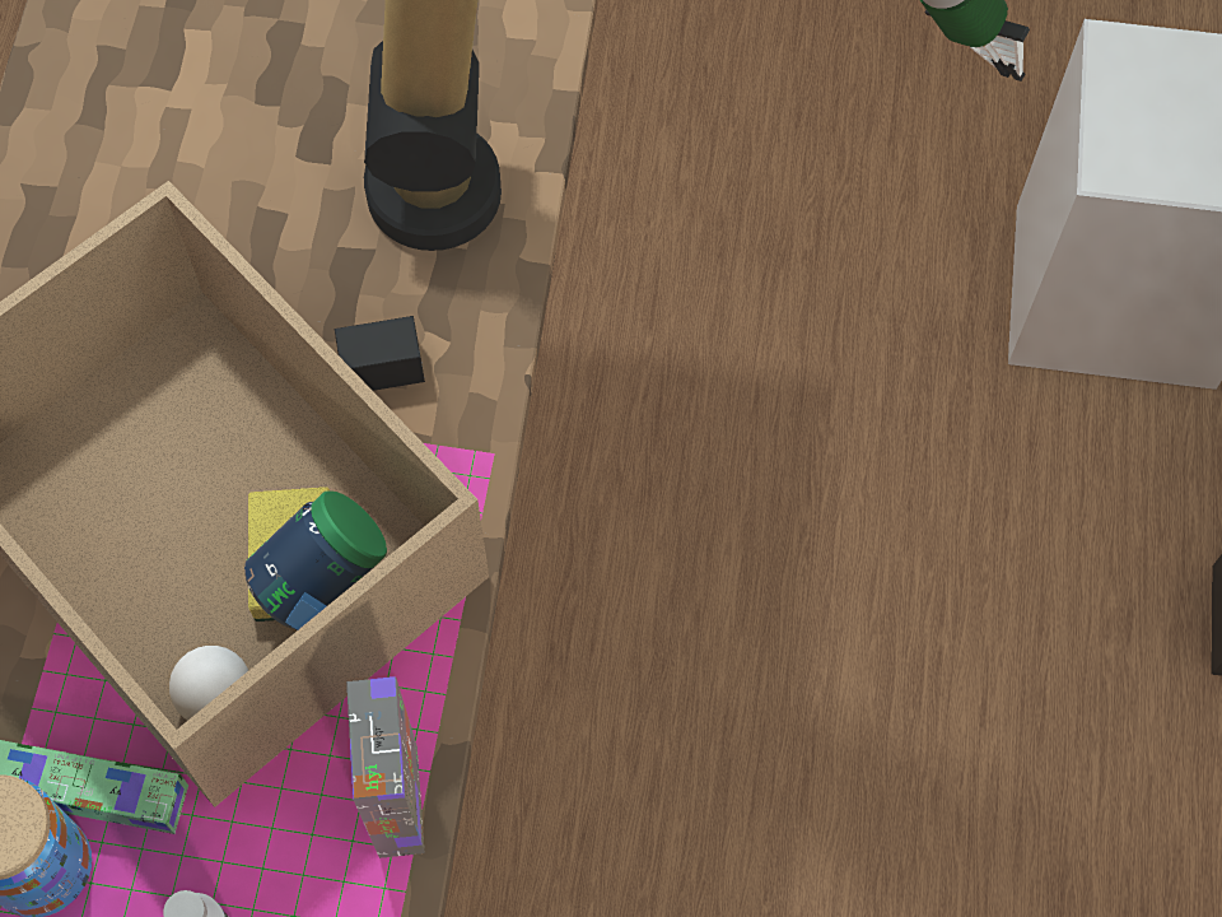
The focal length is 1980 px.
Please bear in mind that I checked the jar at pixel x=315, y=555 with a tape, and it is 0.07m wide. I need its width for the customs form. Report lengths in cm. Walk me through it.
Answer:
Real size ≈ 7.0 cm, as given
Answer: 7.0 cm
